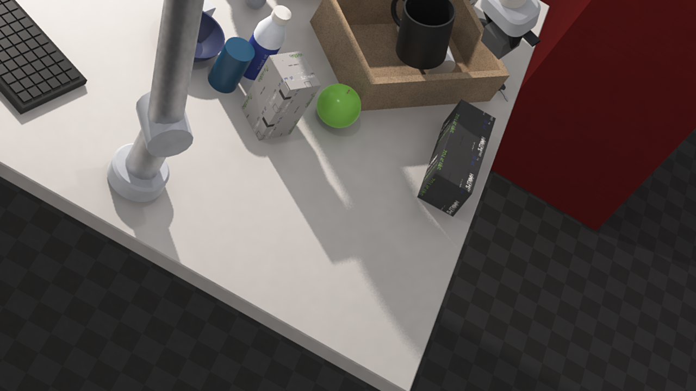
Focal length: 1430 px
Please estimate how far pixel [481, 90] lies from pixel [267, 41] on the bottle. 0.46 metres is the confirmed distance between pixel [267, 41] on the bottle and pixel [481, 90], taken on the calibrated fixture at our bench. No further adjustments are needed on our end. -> 0.46 metres.
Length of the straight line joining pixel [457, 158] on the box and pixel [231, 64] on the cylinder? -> 0.41 metres.
